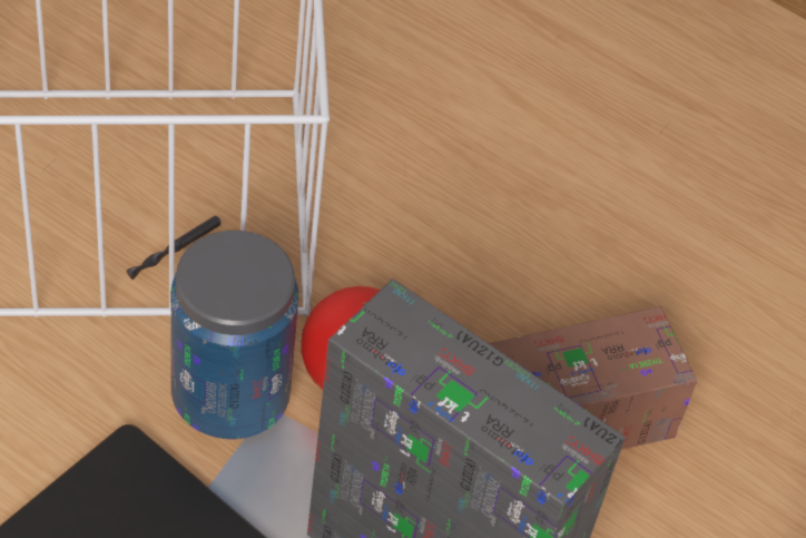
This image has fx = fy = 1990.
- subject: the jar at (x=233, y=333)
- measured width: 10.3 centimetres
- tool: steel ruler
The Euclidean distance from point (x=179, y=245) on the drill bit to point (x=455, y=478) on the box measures 49.5 centimetres.
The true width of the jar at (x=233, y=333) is 10.3 centimetres.
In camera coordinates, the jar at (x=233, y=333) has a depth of 160.7 centimetres.
